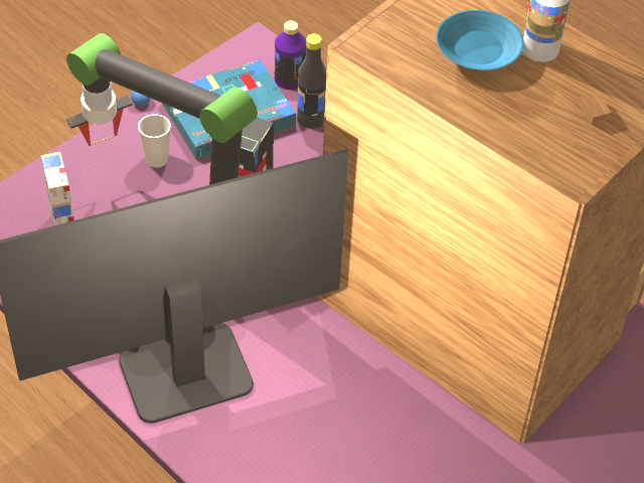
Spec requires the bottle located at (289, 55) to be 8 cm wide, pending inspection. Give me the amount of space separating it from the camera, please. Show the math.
Physical size ≈ 6.5 cm
Opposite edges: (275, 55), (305, 55)
Size in the image = 305 − 275 = 30 px
Focal length ≈ 1490 px
Distance = focal length × physical size ÷ size in the image = 1490 × 6.5 ÷ 30 = 322.8 cm
